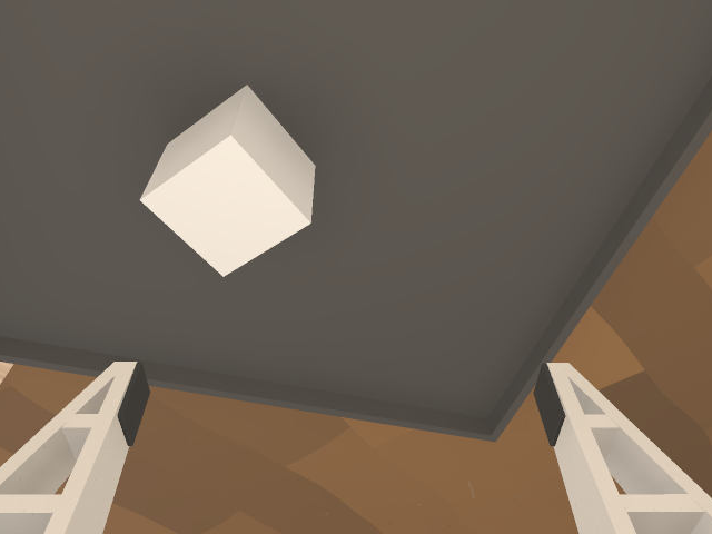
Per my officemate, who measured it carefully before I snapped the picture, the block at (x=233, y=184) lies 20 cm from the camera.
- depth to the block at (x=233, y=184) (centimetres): 20
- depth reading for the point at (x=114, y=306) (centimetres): 28.8
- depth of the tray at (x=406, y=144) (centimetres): 23.7
